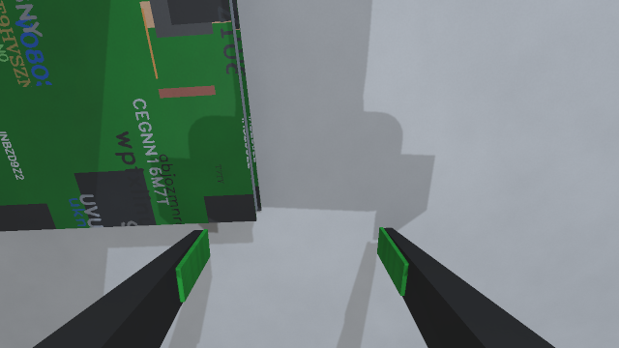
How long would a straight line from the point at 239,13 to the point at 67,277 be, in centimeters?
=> 19.9
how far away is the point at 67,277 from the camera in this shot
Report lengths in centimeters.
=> 16.9
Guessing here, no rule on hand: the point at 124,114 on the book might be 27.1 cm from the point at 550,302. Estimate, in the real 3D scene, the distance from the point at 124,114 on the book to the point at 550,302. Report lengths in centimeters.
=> 27.3
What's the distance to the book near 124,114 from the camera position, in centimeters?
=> 12.3
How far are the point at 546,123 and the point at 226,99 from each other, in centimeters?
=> 16.4
